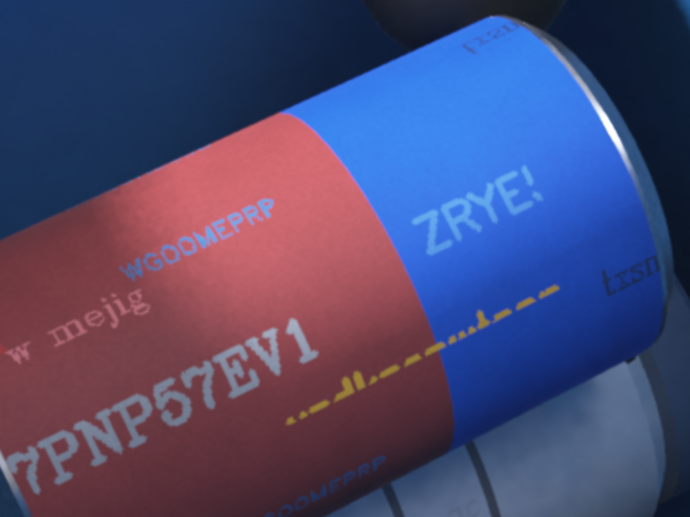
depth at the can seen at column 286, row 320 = 14 in
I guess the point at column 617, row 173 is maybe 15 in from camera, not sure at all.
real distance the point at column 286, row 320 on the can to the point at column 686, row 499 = 6 in
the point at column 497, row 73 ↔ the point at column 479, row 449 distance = 3 in
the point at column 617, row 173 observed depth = 14 in
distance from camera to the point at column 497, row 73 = 15 in
